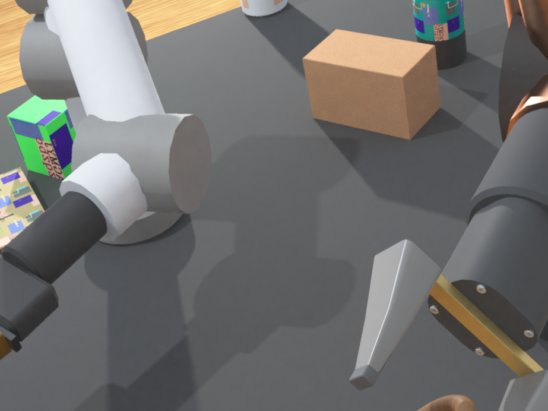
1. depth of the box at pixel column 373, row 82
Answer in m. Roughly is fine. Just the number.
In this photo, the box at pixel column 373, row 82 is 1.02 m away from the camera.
1.02
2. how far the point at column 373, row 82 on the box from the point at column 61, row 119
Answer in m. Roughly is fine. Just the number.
0.33
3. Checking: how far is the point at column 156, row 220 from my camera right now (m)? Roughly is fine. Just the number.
0.97
